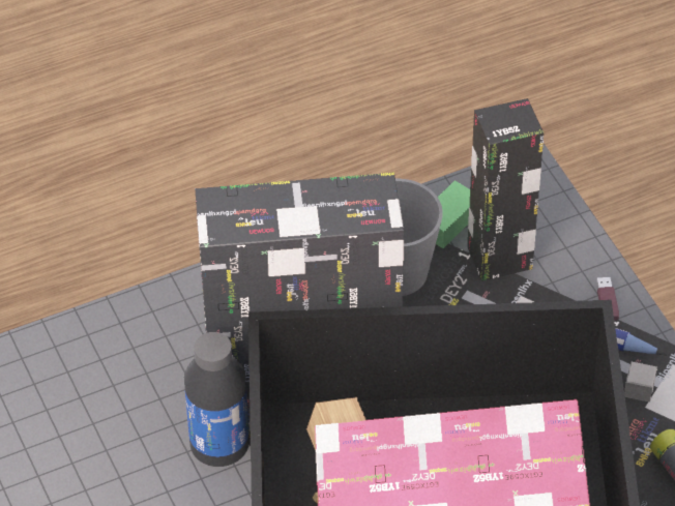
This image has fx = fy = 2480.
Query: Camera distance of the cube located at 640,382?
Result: Depth: 2.11 meters.
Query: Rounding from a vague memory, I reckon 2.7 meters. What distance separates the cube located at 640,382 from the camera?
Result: It's about 2.11 meters away.
